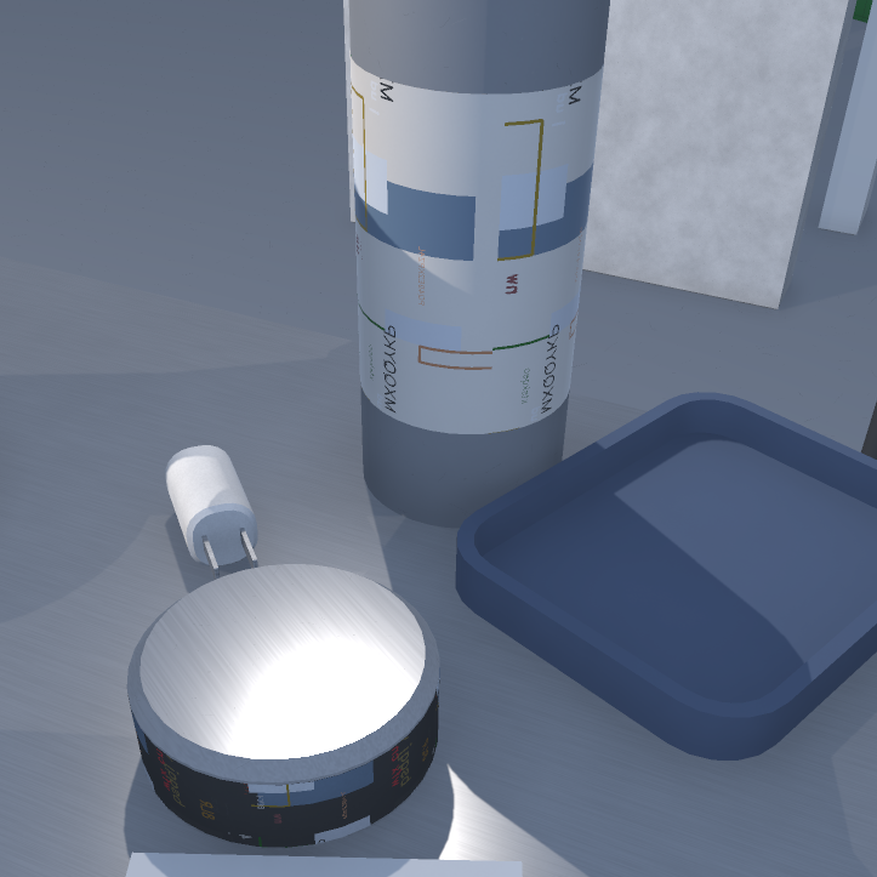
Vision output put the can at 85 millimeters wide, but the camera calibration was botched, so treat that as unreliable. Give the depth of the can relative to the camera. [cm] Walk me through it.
Real span ≈ 8.1 cm
Edges: (130, 706), (438, 706)
Apparent span = 438 - 130 = 308 px
Focal length ≈ 1150 px
Distance = focal length × real span / apparent span = 1150 × 8.1 / 308 = 30.2 cm
